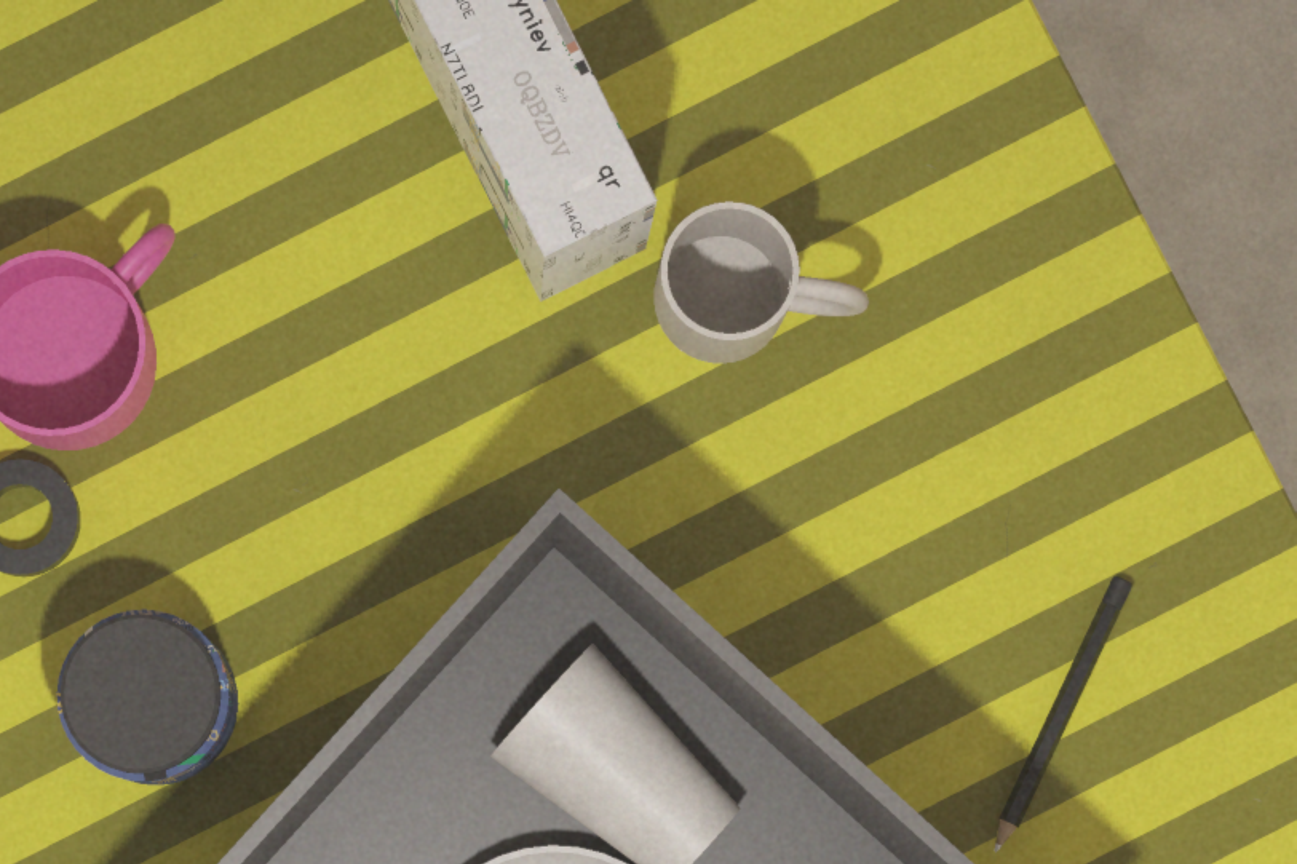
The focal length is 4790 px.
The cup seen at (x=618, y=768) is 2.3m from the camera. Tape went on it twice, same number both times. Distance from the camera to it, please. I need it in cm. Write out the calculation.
Depth ≈ 230.0 cm (your figure)
No estimate is needed, so the answer is 230.0 cm.
